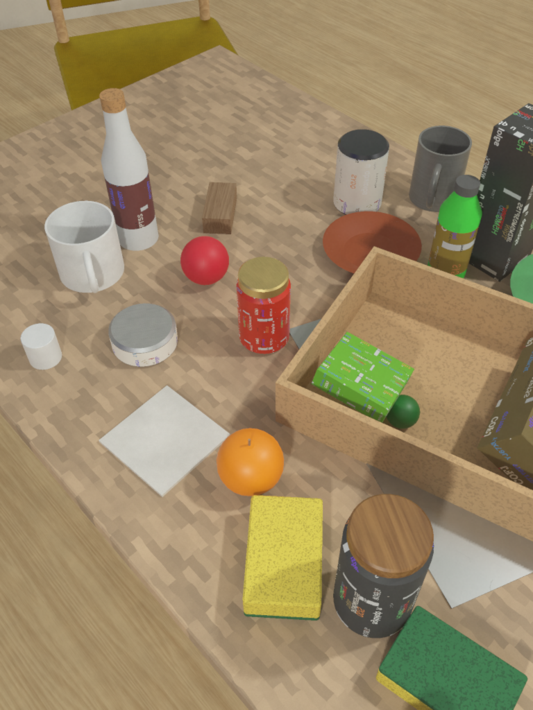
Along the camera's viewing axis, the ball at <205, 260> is 0.96m out.
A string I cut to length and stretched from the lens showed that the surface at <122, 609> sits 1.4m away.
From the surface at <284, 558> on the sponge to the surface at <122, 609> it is 0.8m.
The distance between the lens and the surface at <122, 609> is 1.4m.
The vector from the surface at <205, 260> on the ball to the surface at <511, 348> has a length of 0.42m.
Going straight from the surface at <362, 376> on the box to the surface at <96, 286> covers 0.38m.
